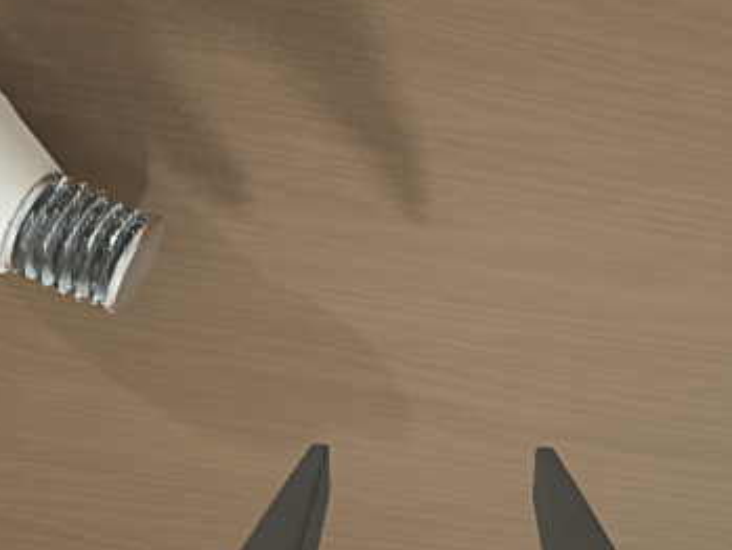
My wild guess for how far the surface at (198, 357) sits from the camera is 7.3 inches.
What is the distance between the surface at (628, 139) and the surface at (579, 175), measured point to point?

0.6 inches or so.

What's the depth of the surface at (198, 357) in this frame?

9 inches.

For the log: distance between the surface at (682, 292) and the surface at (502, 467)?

It's about 2.9 inches.

